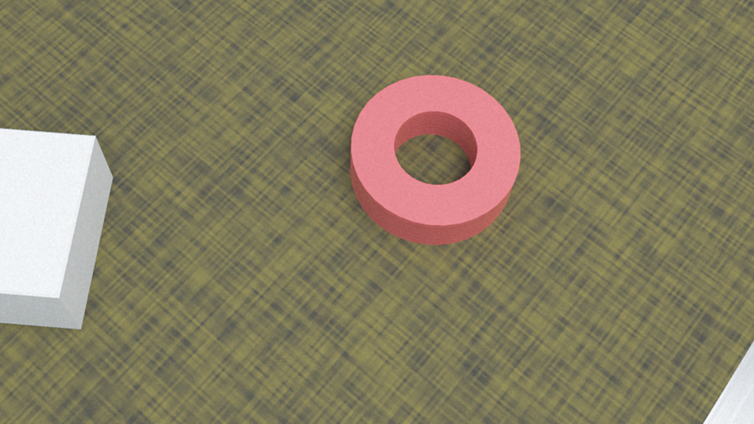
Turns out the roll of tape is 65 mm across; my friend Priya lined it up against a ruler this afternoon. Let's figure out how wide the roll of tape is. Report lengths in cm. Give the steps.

Actual span ≈ 6.5 cm (your figure)
There's nothing to calculate: the width is 6.5 cm.
